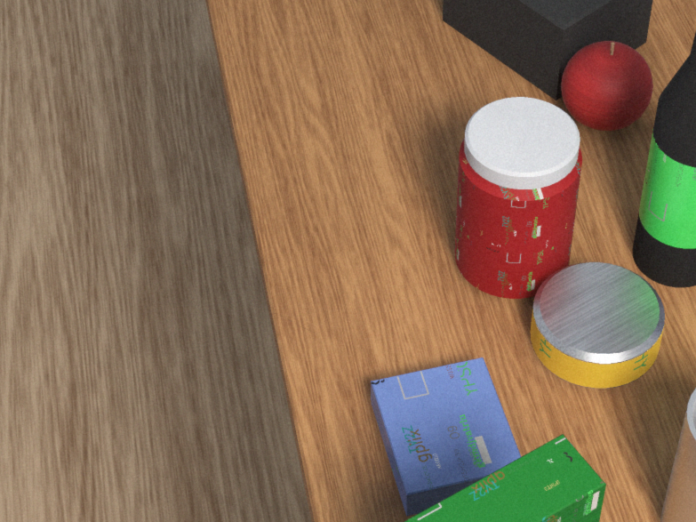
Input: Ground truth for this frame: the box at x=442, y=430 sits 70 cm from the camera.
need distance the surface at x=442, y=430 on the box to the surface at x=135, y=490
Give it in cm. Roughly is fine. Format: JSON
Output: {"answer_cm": 81}
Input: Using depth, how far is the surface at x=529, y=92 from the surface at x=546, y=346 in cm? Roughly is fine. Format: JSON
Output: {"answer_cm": 20}
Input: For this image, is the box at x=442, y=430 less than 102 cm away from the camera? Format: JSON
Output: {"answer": true}
